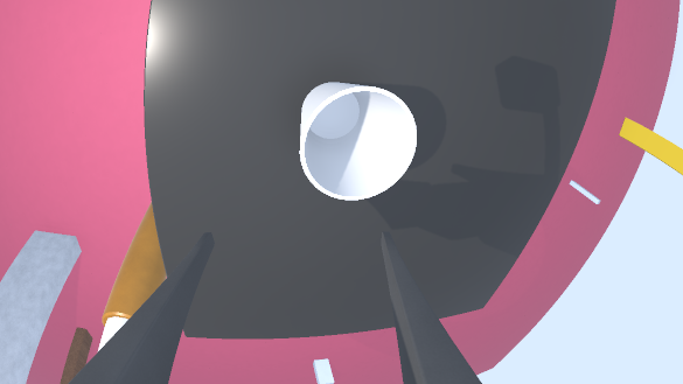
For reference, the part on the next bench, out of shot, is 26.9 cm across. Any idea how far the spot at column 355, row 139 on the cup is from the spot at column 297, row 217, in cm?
approx 11.2 cm

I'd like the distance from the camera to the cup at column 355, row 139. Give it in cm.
It's roughly 26.1 cm from the lens.

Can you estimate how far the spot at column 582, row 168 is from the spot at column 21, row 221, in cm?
It's about 414.3 cm.

